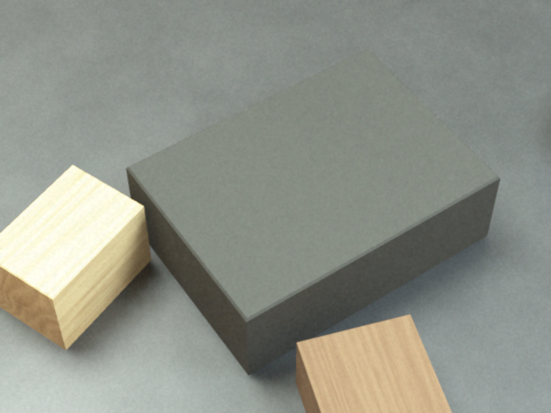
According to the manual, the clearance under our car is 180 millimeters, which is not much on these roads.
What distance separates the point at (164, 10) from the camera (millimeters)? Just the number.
537
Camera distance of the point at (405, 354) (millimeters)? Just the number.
395
